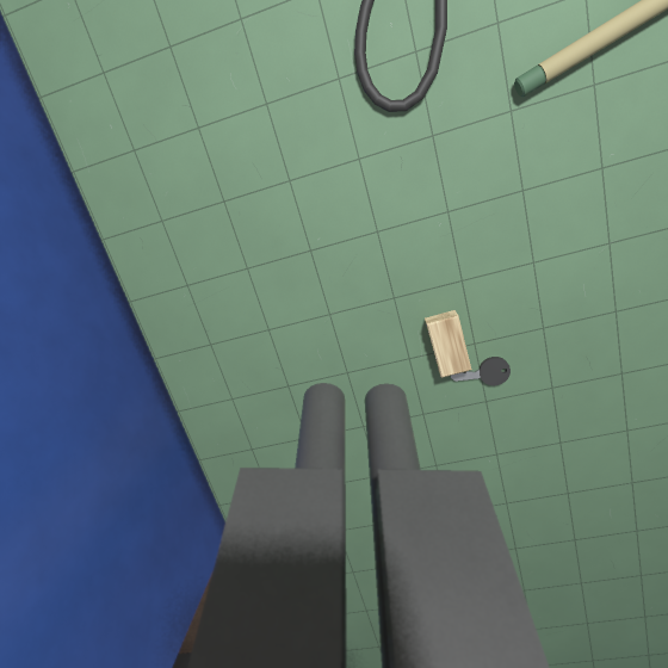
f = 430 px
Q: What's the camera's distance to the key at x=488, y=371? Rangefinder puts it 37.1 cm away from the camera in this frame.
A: The camera is 37.1 cm from the key at x=488, y=371.
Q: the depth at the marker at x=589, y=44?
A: That's 28.2 cm.
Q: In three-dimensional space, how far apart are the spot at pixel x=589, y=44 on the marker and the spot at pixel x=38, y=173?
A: 74.6 cm
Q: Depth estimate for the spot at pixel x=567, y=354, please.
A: 36.4 cm from the camera.
